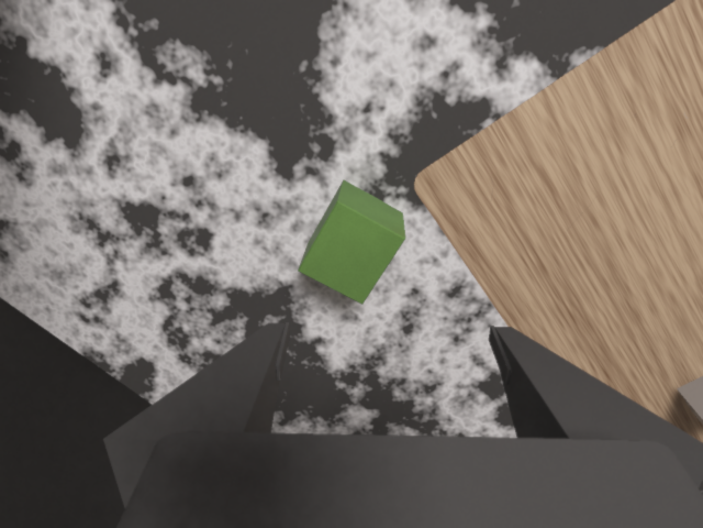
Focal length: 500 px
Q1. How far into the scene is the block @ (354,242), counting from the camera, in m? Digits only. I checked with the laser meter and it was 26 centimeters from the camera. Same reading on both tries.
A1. 0.26

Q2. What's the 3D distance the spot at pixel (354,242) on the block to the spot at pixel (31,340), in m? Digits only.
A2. 0.491

